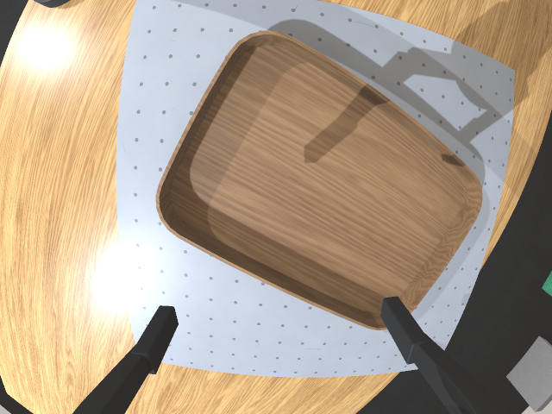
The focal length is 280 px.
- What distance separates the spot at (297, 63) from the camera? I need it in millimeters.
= 200
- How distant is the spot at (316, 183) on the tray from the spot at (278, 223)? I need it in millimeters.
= 46
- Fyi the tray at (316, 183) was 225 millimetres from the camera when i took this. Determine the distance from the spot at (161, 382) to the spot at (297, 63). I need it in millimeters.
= 390
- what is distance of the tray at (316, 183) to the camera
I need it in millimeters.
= 225
